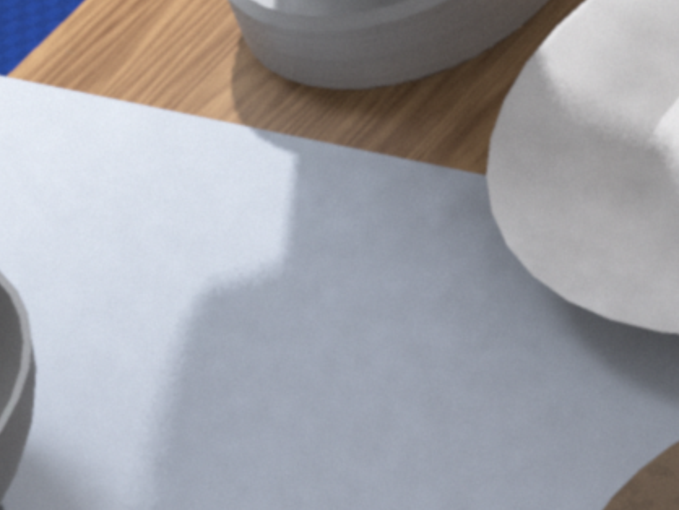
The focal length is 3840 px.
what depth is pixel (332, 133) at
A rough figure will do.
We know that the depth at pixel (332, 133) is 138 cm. 138 cm.
